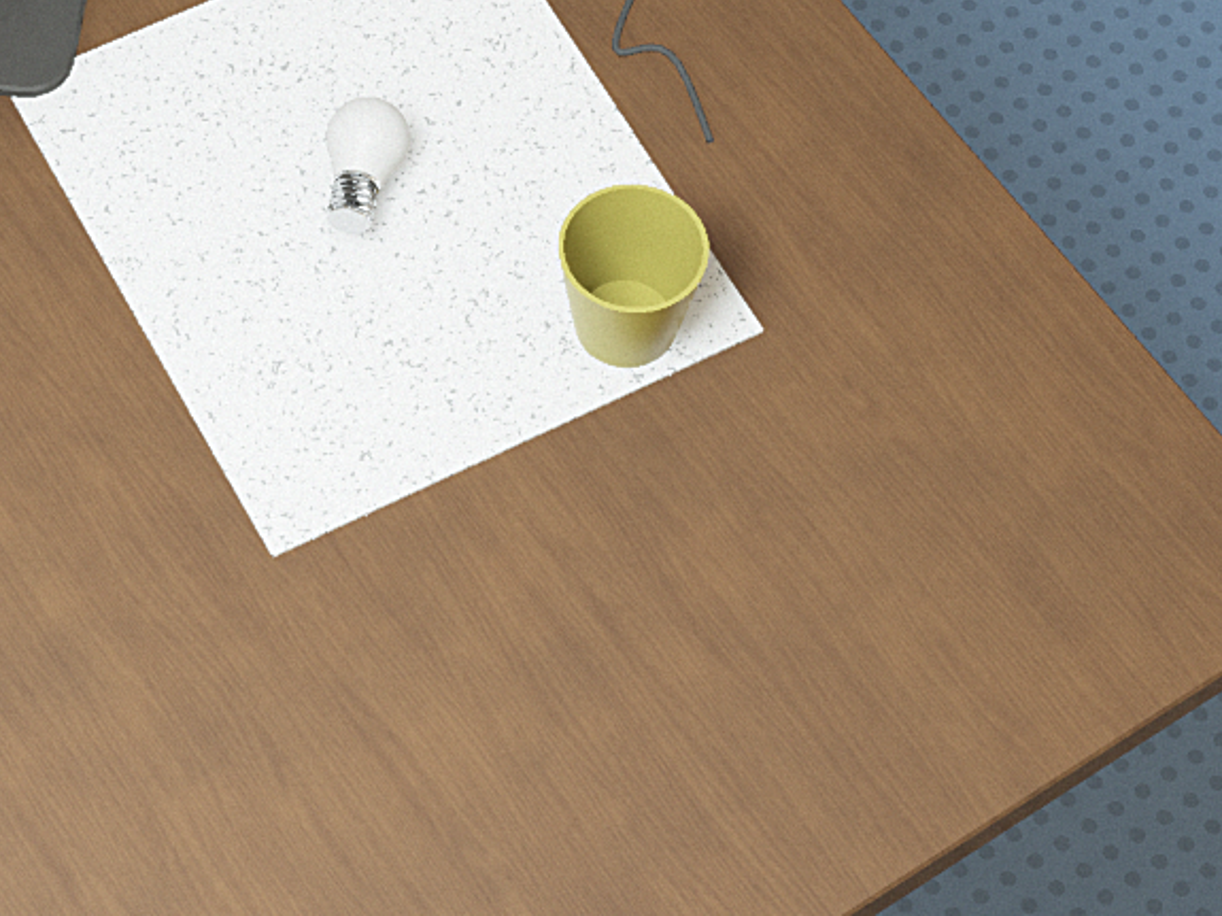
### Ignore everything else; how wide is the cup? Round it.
approximately 8 cm

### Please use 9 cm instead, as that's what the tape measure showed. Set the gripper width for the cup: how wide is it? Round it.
9 cm

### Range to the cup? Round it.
approximately 265 cm

